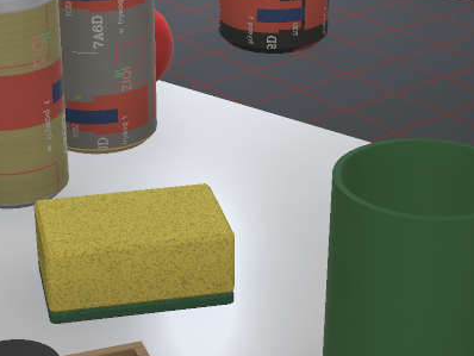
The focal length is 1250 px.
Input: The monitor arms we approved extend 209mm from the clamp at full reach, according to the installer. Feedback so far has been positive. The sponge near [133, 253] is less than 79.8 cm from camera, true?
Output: Yes.
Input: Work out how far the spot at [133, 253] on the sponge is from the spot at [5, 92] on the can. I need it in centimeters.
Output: My estimate is 14.1 cm.
